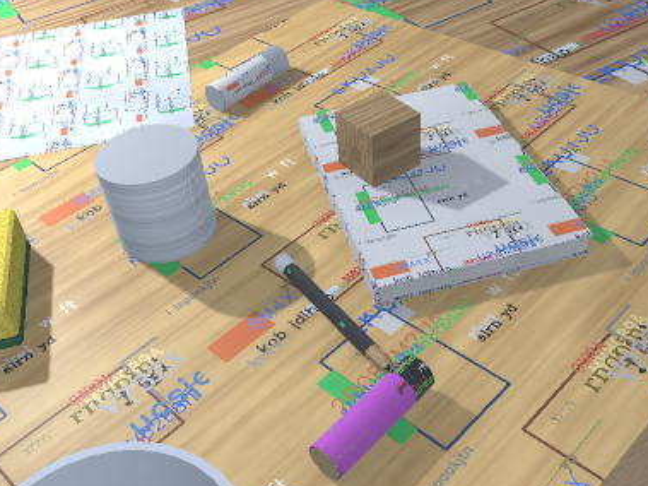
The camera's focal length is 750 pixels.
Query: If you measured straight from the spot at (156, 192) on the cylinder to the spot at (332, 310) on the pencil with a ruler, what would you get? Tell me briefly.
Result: The distance is about 11.4 cm.
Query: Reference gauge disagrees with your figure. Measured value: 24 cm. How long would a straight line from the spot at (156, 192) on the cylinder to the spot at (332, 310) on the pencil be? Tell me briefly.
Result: 24 cm
